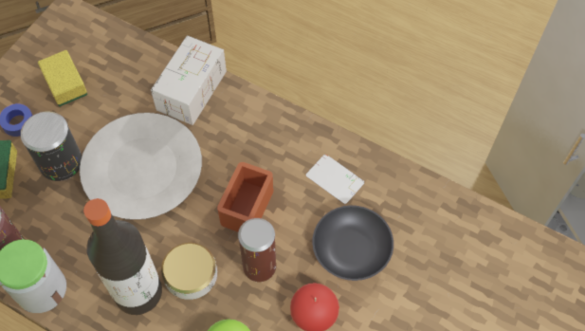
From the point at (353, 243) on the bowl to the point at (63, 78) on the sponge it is 0.59 m.
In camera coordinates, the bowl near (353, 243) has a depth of 1.27 m.
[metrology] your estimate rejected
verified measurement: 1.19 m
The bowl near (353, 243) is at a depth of 1.19 m.
